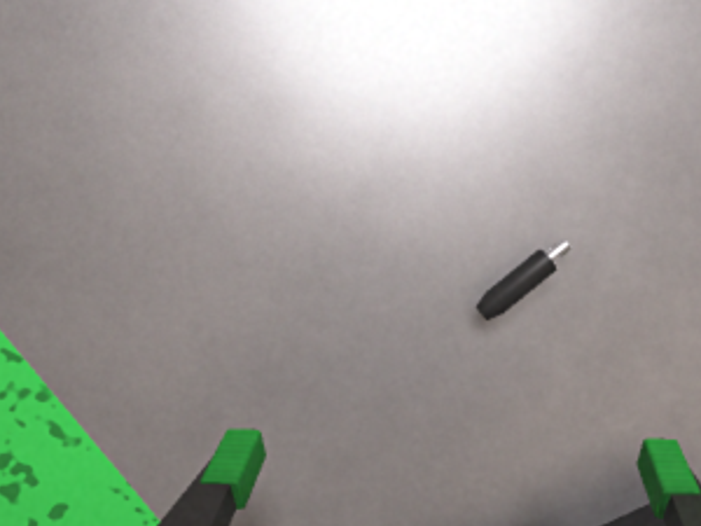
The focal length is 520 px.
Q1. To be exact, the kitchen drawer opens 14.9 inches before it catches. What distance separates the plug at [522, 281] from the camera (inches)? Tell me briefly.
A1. Around 7.8 inches.

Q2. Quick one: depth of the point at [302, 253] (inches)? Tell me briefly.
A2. About 8.4 inches from the camera.

